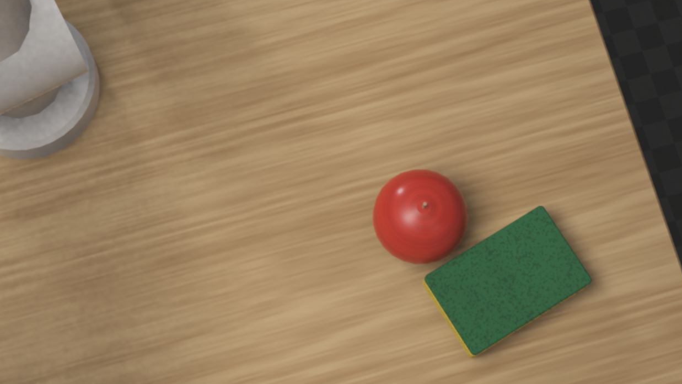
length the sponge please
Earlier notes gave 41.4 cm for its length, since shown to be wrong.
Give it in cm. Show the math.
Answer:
Depth ≈ 111.0 cm
Edges: (445, 319), (567, 242)
Size in pixels = √((567 − 445)² + (319 − 242)²) = 144 px
Focal length ≈ 1510 px
True size = depth × size in pixels ÷ focal length = 111.0 × 144 ÷ 1510 = 10.6 cm
